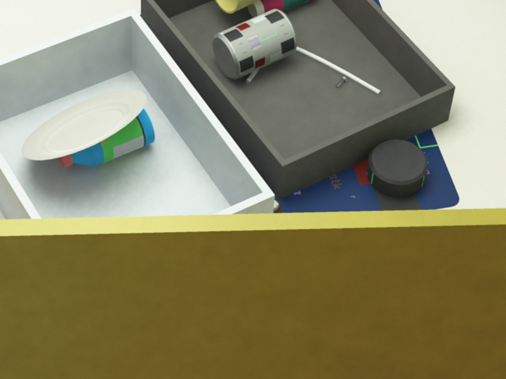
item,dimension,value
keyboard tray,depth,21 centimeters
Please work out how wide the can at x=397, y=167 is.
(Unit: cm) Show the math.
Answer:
Depth ≈ 215.0 cm
Edge pixels: (368, 163), (426, 172)
Size in the image = √((426 − 368)² + (172 − 163)²) = 59 px
Focal length ≈ 1510 px
True size = depth × size in the image / focal length = 215.0 × 59 / 1510 = 8.4 cm
